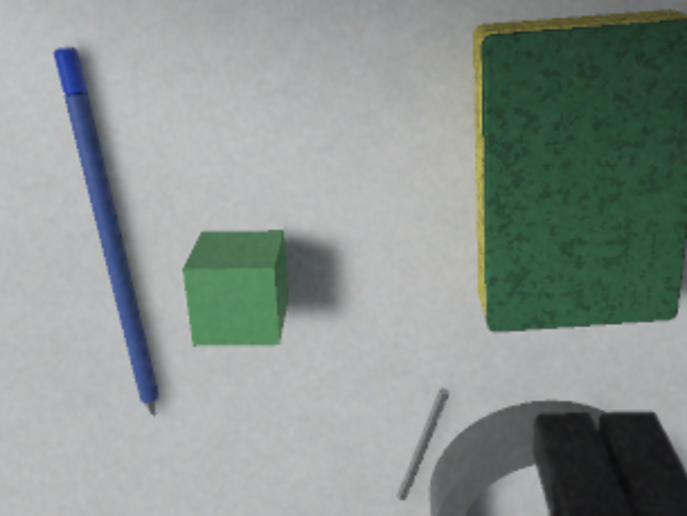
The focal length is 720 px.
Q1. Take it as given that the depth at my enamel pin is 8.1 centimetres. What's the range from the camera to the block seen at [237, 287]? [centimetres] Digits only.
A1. 24.3

